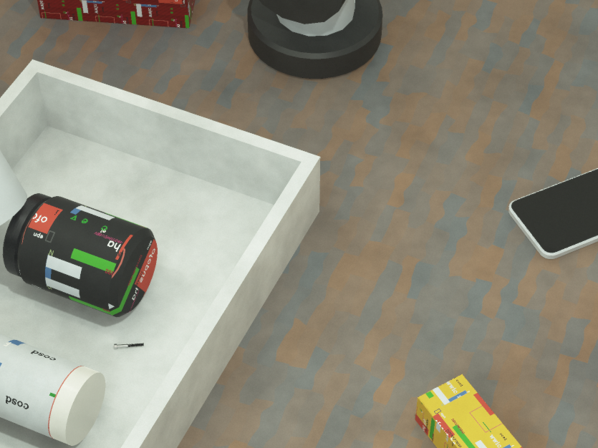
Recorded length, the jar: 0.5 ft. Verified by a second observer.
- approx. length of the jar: 0.5 ft
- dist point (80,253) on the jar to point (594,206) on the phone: 1.8 ft
